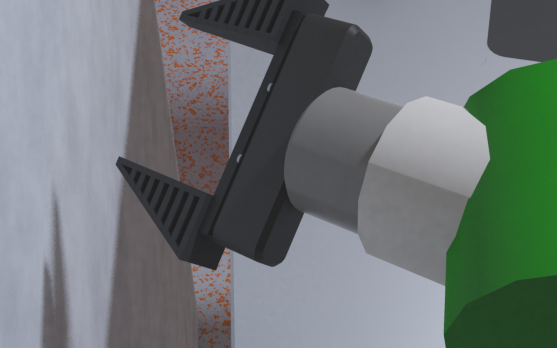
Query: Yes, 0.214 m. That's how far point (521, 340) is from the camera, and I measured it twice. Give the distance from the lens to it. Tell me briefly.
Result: According to the information above, 0.214 m.
